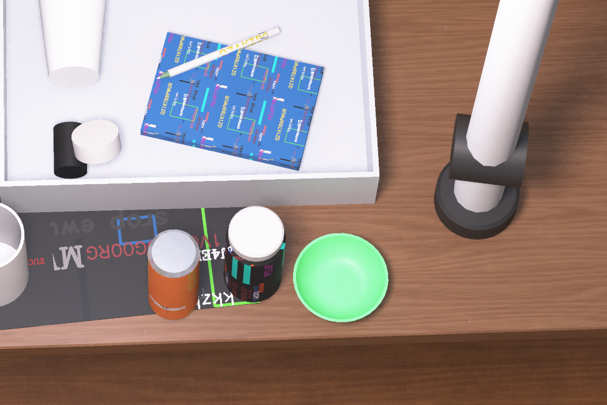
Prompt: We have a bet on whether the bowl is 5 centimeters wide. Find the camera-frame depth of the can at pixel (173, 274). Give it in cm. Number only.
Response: 297

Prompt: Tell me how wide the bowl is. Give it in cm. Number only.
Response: 10

